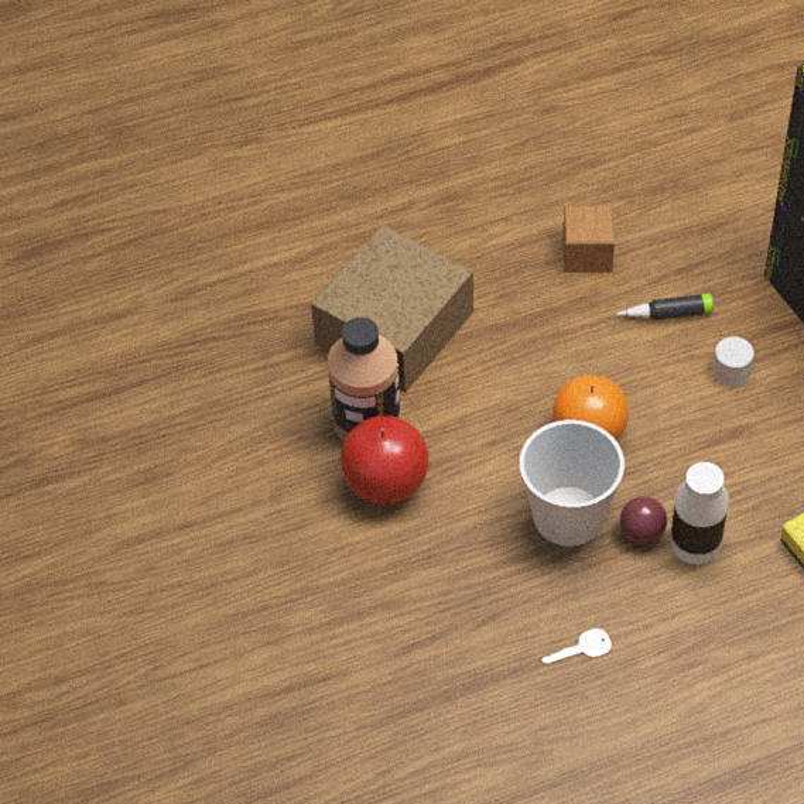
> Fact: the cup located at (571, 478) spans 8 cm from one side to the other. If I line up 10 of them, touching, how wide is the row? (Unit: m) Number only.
0.8
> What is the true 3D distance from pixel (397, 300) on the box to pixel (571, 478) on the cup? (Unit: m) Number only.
0.23
